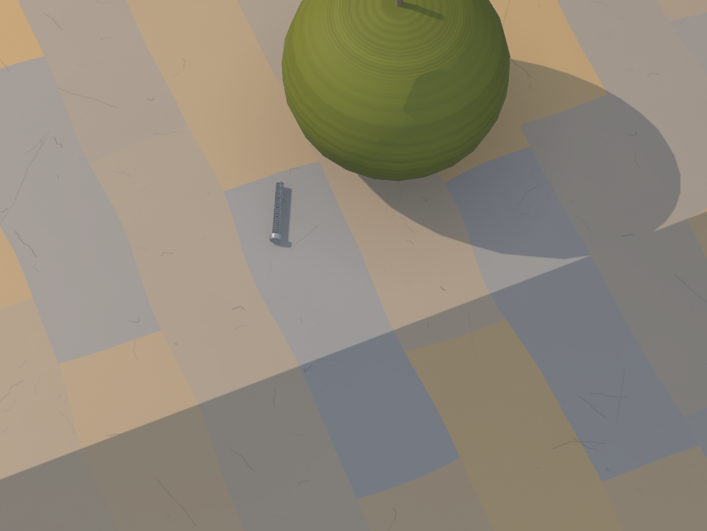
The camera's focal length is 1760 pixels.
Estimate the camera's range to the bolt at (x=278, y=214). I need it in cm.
65 cm

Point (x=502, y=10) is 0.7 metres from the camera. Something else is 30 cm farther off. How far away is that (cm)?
100 cm

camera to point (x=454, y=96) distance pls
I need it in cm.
60.7 cm

